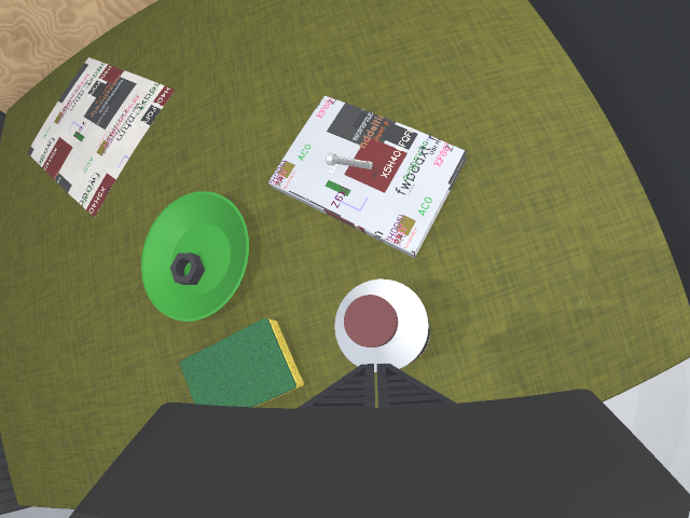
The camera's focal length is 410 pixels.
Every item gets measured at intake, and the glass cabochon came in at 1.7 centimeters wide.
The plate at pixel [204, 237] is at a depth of 43.5 centimeters.
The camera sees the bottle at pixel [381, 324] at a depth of 22.5 centimeters.
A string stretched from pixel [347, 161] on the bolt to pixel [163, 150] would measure 26.3 centimeters.
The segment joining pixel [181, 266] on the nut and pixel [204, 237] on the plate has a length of 4 centimeters.
